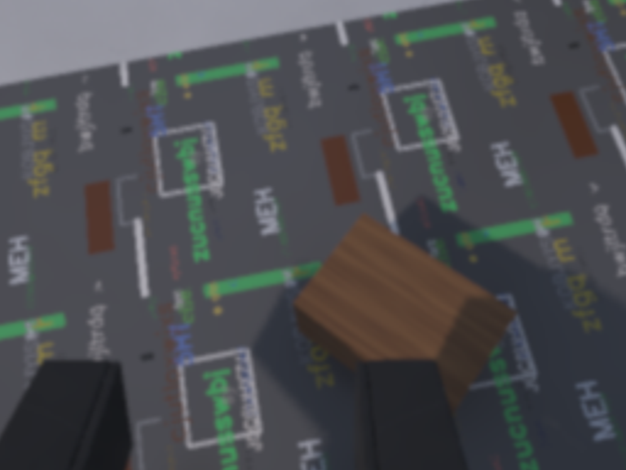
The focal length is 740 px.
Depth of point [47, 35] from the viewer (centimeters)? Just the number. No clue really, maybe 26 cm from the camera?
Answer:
21.4
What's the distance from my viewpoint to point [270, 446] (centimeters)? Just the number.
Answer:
14.3
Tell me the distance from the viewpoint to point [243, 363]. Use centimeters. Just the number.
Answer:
14.9
